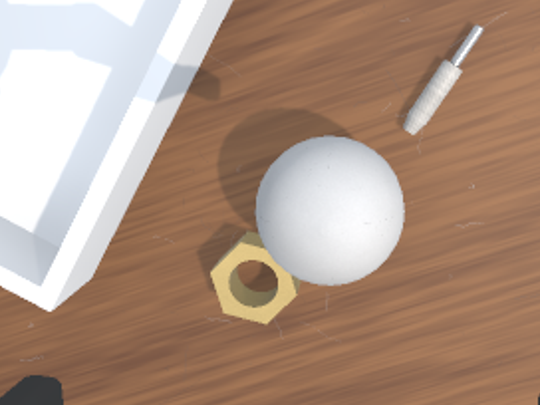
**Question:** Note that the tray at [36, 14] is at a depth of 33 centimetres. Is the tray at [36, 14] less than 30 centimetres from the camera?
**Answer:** no

